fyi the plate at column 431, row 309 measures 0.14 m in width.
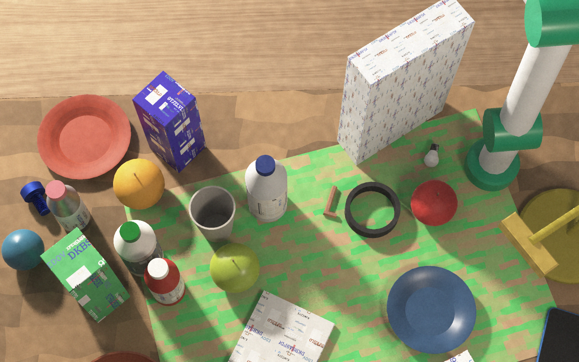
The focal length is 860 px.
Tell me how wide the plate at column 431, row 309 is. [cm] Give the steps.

Physical size ≈ 14.0 cm (given)
There's nothing to calculate: the width is 14.0 cm.
